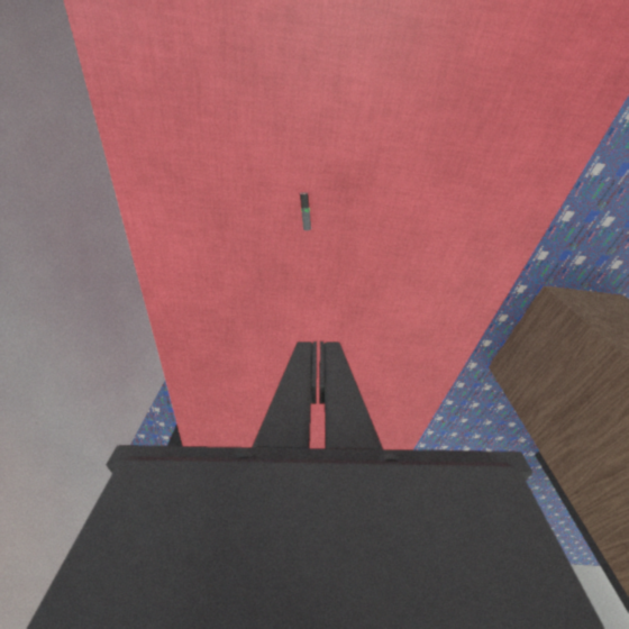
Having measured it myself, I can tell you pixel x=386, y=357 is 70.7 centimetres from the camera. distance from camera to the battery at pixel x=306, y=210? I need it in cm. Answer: ~48.8 centimetres
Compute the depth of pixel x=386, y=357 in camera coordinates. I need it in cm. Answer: 70.7 centimetres
